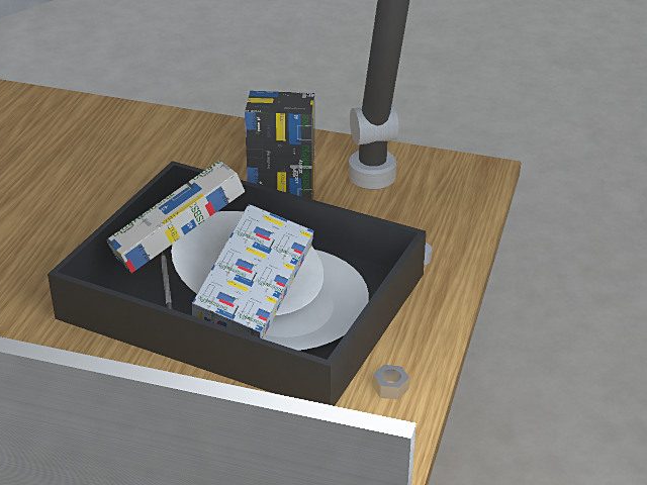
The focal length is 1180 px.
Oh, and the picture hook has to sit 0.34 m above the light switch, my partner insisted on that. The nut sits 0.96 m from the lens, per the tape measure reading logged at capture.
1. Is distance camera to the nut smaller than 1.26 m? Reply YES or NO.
YES
